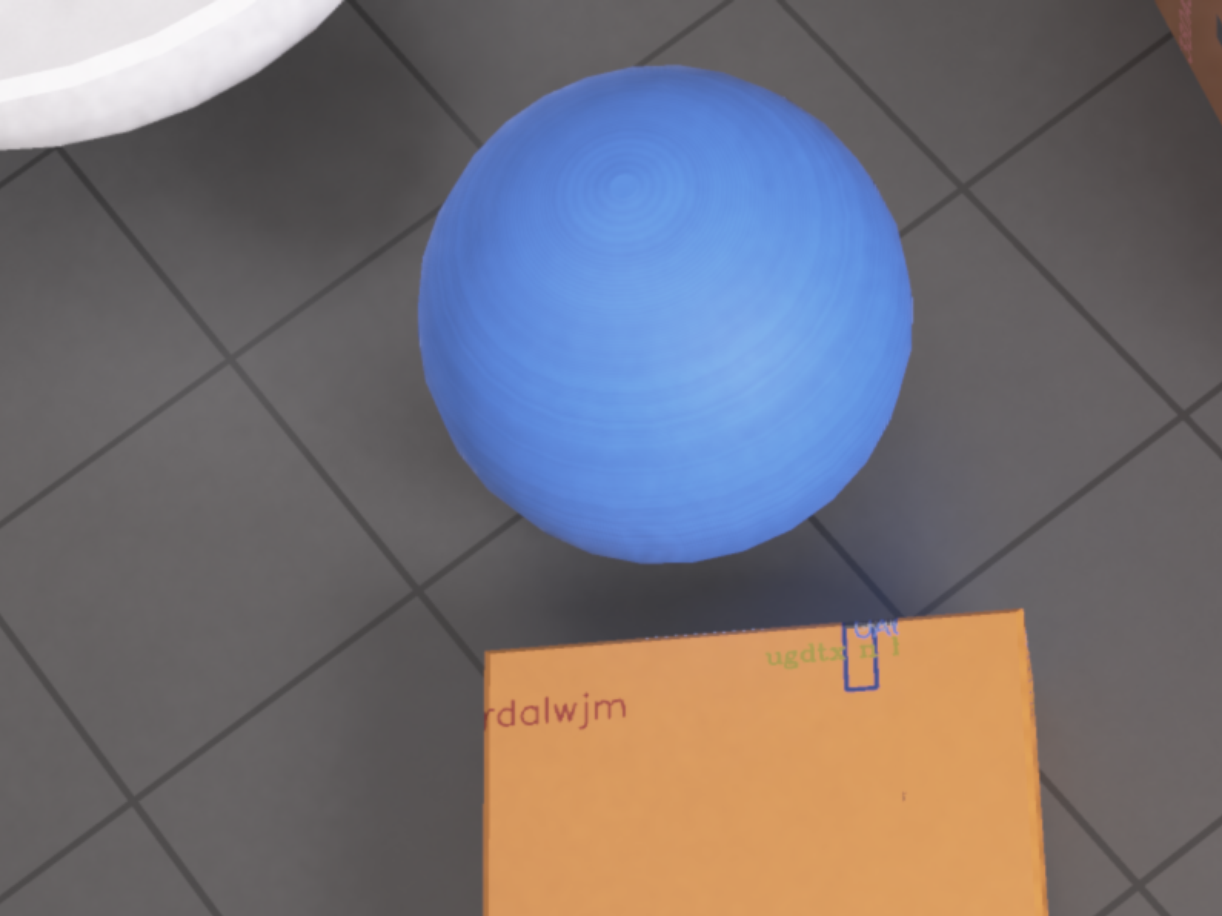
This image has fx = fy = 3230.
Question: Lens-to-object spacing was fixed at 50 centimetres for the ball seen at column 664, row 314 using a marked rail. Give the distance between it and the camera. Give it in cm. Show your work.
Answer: Depth ≈ 50.0 cm (from the question)
So the depth is 50.0 cm.
